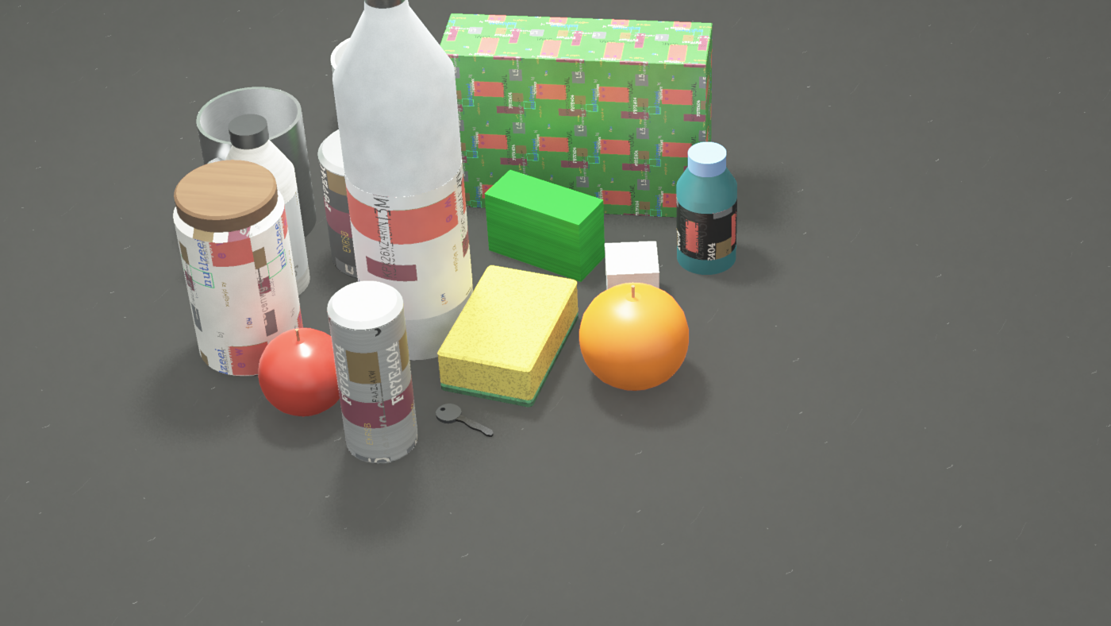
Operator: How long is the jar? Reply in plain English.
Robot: close to 0.16 meters
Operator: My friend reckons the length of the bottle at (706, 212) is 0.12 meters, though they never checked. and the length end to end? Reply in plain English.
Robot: I'd put the bottle at (706, 212) at 0.11 meters.
